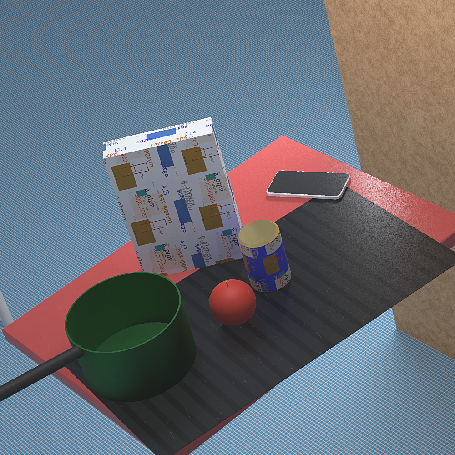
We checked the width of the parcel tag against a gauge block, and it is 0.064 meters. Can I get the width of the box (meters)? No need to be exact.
0.2 meters
